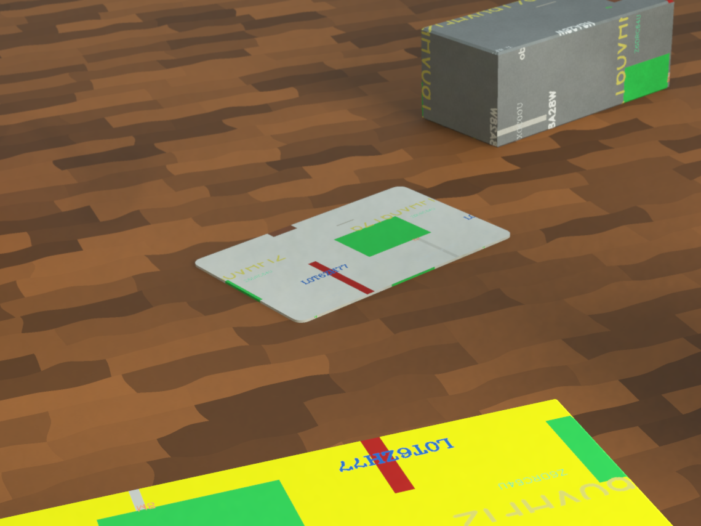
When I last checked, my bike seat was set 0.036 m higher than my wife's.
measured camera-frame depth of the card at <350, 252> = 0.483 m
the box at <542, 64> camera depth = 0.559 m
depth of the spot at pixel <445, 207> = 0.511 m
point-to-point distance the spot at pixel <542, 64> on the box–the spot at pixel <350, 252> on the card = 0.122 m
